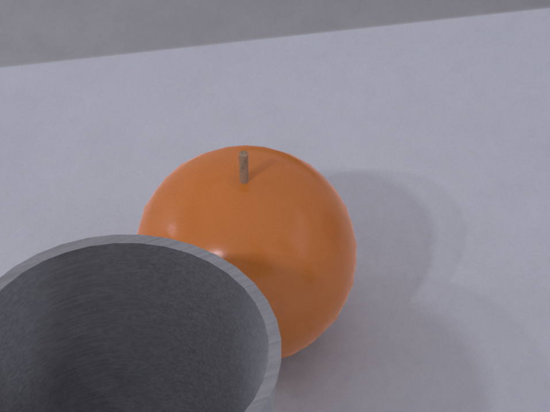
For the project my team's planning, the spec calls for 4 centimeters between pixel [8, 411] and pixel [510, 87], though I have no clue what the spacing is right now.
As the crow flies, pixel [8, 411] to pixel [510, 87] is 23.5 centimeters.
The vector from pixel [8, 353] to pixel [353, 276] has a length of 11.4 centimeters.
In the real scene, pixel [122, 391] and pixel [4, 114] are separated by 16 centimeters, point to point.
